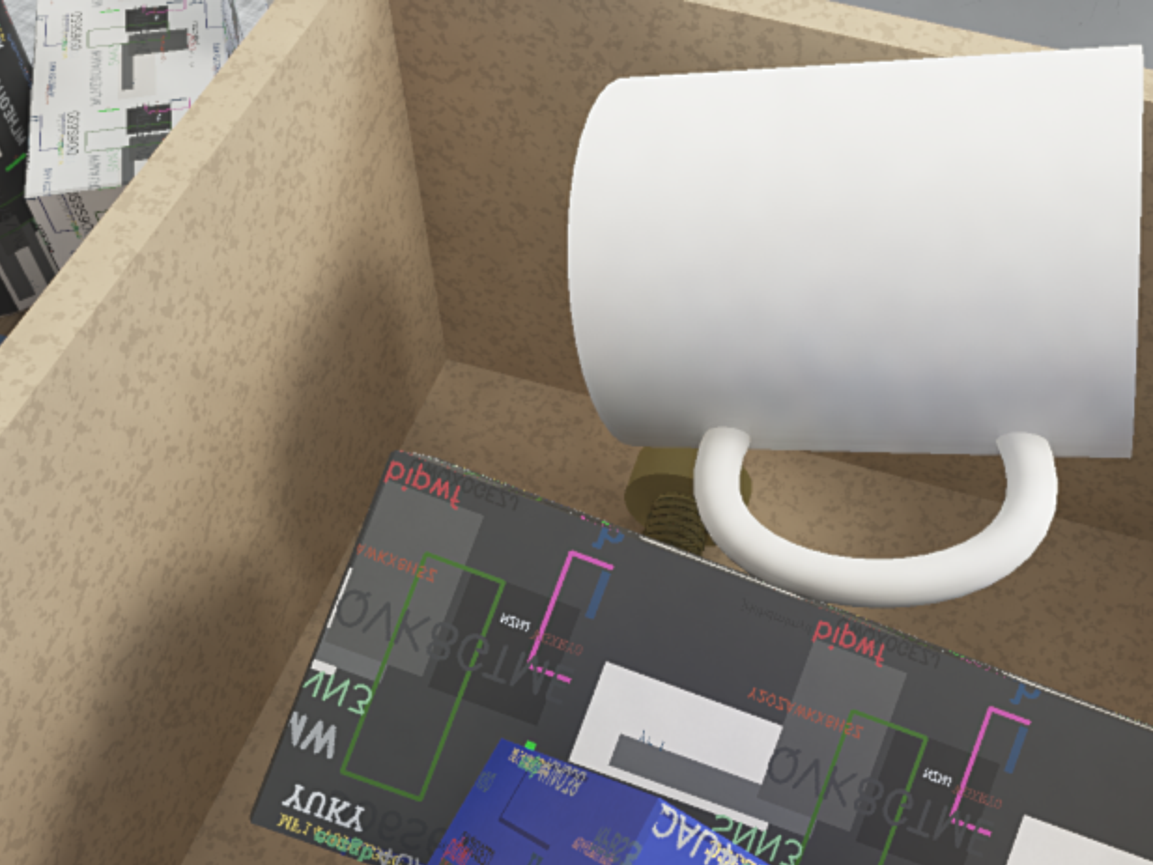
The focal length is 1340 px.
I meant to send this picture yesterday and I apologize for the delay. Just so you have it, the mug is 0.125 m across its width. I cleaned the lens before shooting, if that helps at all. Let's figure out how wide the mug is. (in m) Width-wise, the mug comes in at 0.125 m.
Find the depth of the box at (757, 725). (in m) The depth at the box at (757, 725) is 0.275 m.
